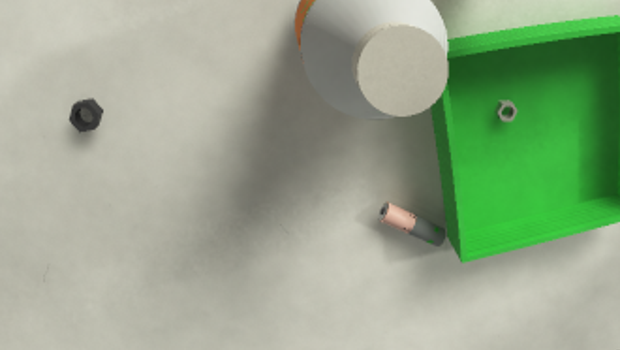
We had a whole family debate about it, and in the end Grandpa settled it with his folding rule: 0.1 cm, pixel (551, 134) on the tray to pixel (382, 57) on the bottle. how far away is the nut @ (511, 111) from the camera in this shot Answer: 33.1 cm.
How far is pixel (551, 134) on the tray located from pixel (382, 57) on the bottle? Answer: I think there's been a mix-up: it looks like 23.7 cm, not 0.1 cm.
